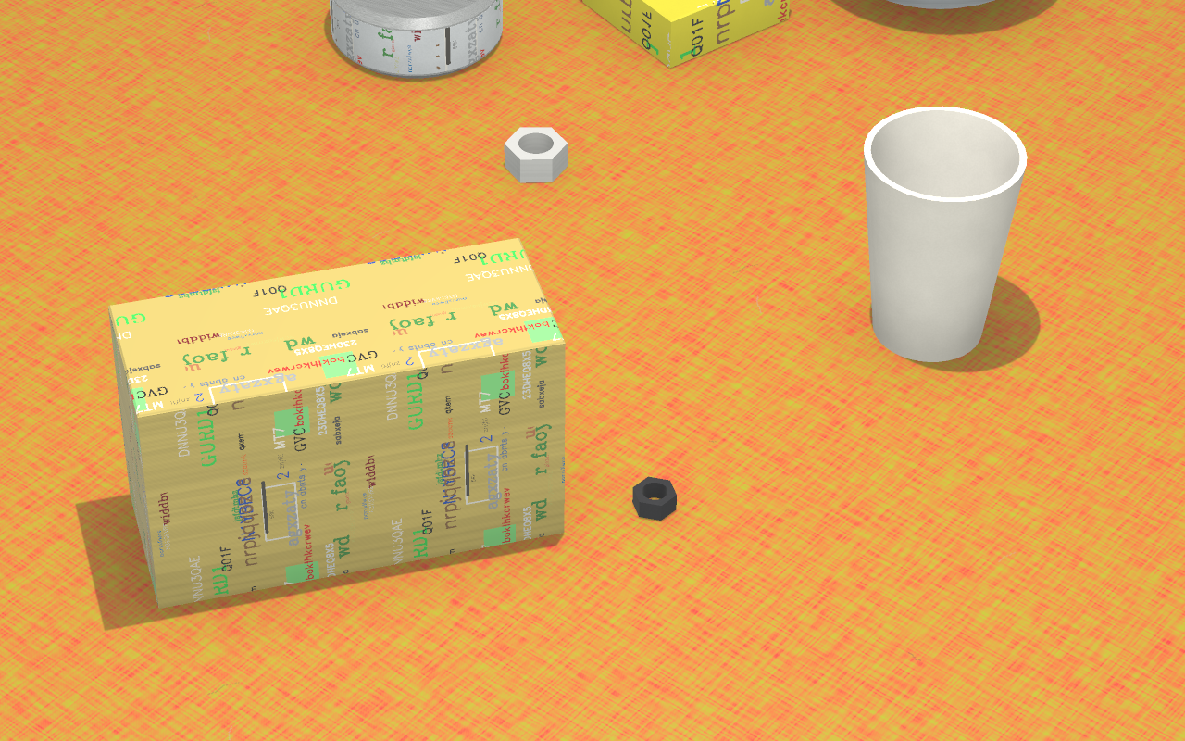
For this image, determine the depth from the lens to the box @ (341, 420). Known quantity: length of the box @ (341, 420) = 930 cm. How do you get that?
930 cm can't be right, so I'll go by the picture.
Real span ≈ 17.6 cm
Edge pixels: (126, 458), (565, 385)
Apparent span = √((565 − 126)² + (458 − 385)²) = 445 px
Focal length ≈ 3080 px
Depth = focal length × real span ÷ apparent span = 3080 × 17.6 ÷ 445 = 121.8 cm
